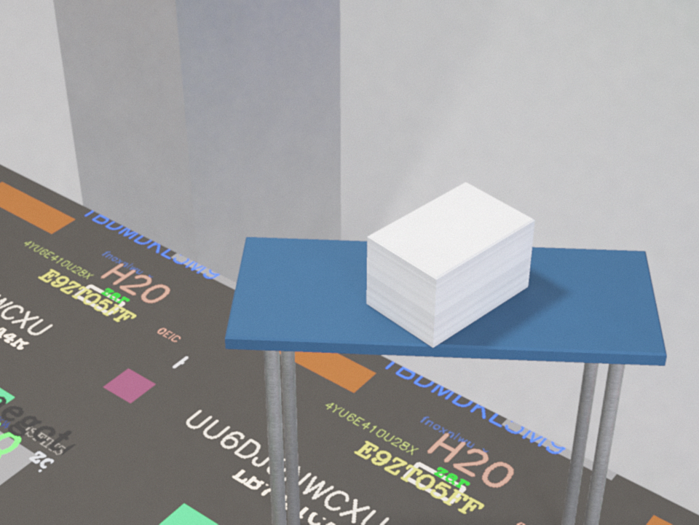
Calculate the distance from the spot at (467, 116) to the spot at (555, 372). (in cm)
about 72.3 cm

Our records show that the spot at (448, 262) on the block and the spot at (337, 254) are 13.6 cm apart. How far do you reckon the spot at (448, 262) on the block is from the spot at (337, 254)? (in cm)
13.6 cm

